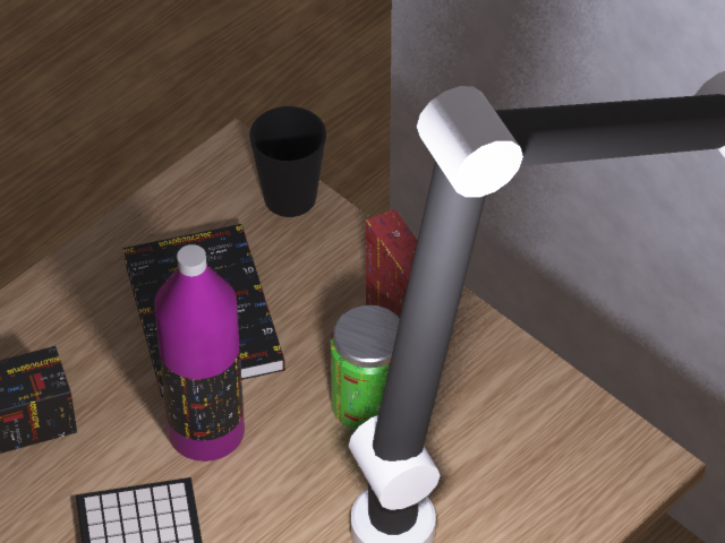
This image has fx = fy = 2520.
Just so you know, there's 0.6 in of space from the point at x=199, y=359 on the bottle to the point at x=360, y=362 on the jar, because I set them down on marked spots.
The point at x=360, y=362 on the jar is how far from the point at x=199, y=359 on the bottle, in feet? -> It looks closer to 0.6 feet, so I'd double-check that 0.6 in.
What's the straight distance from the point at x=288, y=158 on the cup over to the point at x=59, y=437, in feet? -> about 1.5 feet
